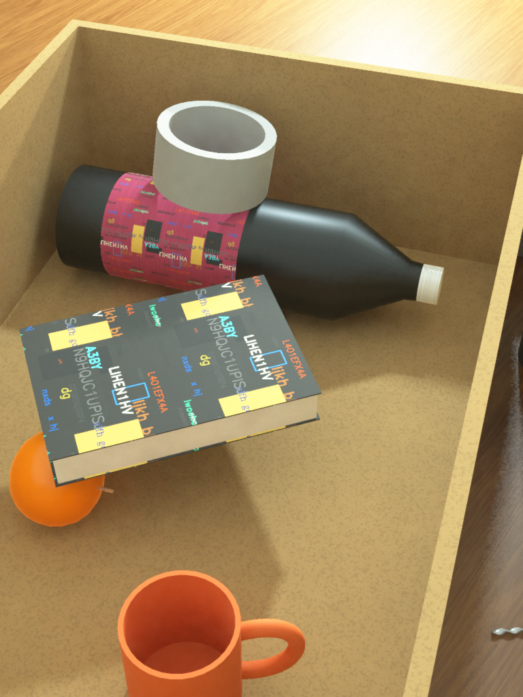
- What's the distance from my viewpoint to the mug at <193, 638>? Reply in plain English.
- Depth: 627 millimeters.
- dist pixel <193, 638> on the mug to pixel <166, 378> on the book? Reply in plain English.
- Close to 164 millimeters.
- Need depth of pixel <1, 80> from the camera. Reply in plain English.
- 1134 millimeters, roughly.
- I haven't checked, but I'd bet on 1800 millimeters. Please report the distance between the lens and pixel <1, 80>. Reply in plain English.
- About 1134 millimeters from the camera.
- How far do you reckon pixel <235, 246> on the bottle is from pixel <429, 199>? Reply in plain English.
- It comes to 185 millimeters.
